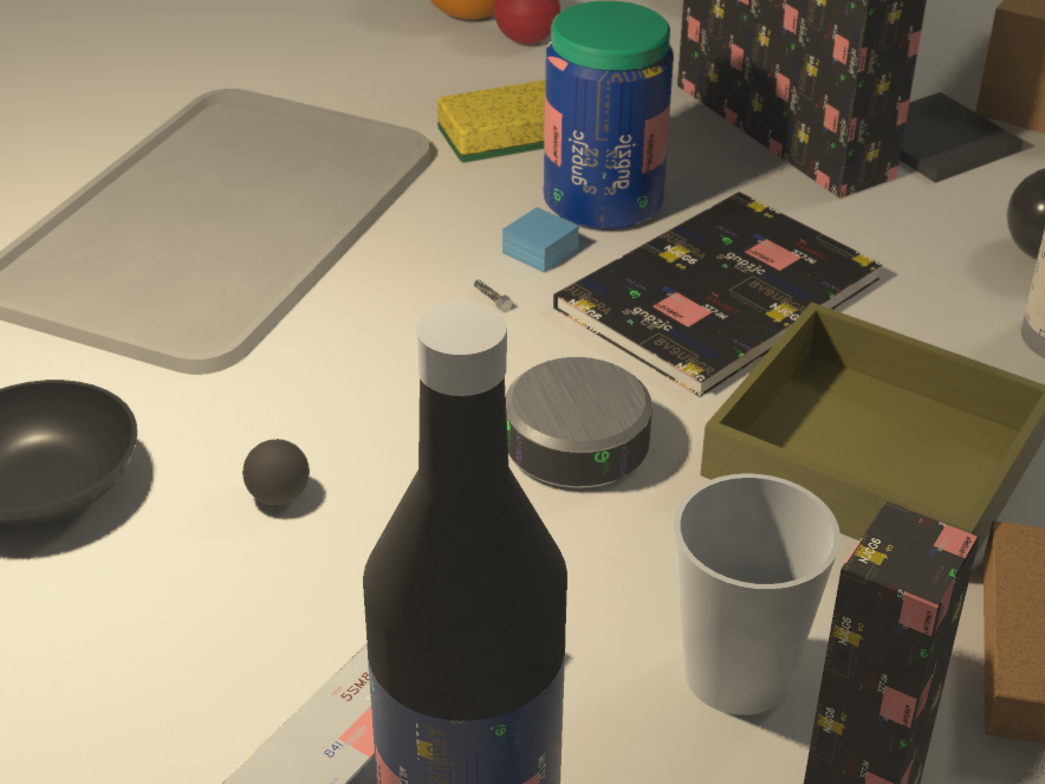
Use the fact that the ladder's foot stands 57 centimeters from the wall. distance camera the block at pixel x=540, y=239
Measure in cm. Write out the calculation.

True size ≈ 4.7 cm
Edges: (508, 225), (572, 254)
Size in the image = √((572 - 508)² + (254 - 225)²) = 70 px
Focal length ≈ 1620 px
Depth = focal length × true size / size in the image = 1620 × 4.7 / 70 = 108.8 cm
